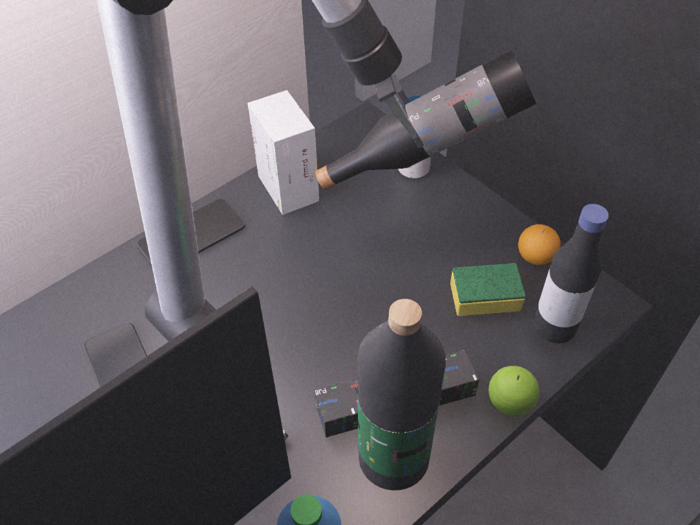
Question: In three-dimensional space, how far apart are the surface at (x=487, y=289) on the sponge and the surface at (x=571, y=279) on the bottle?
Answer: 0.146 m

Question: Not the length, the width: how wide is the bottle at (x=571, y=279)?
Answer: 0.058 m

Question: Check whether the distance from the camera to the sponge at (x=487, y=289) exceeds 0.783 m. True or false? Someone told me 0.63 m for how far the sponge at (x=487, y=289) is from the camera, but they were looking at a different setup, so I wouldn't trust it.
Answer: true

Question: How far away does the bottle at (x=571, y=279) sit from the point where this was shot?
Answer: 0.926 m

